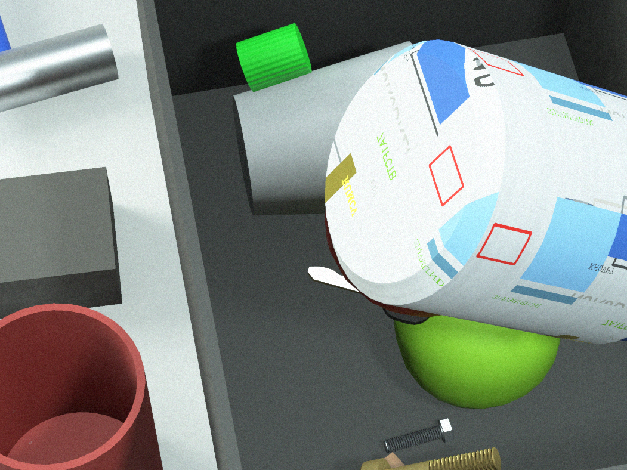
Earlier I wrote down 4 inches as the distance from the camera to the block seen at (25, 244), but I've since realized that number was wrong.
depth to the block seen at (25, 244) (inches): 33
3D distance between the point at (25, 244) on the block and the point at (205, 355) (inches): 7
